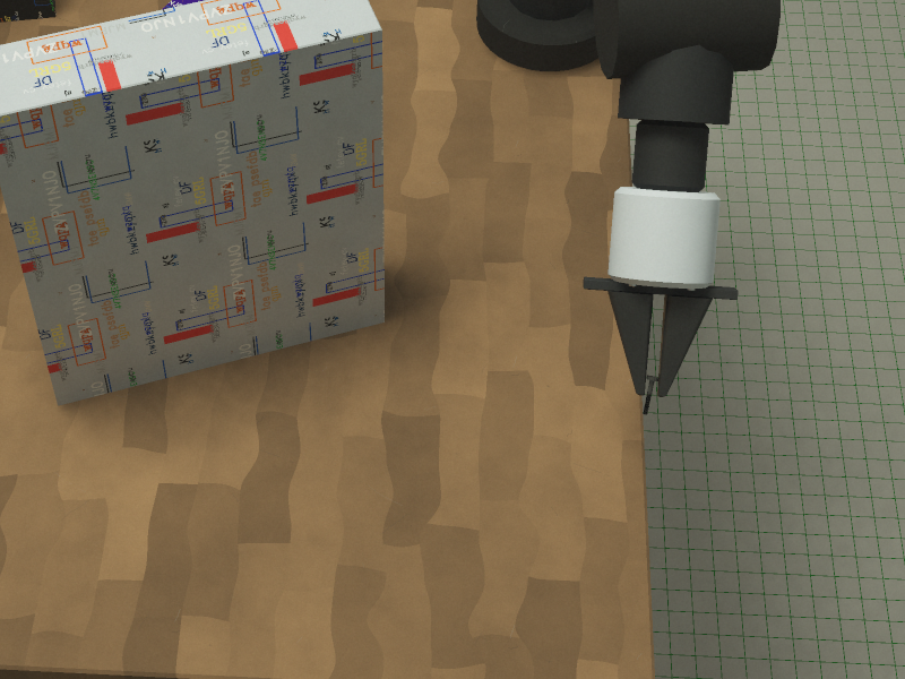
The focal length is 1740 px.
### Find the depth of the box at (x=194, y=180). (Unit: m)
1.038 m

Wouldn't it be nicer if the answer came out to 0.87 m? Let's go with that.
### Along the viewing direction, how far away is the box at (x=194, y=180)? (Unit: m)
1.038 m

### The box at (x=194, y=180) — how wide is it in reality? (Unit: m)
0.228 m

